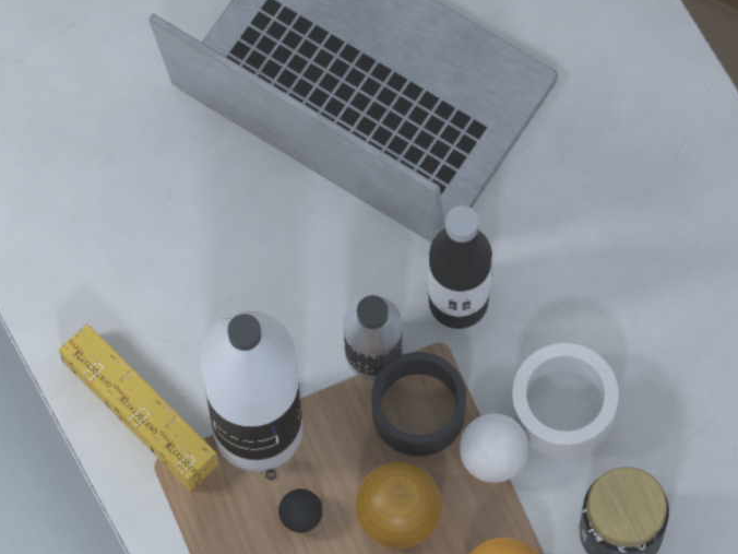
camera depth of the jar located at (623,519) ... 10.6 ft
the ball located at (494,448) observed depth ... 10.8 ft
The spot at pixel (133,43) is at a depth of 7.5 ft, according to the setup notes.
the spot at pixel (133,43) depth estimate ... 7.5 ft
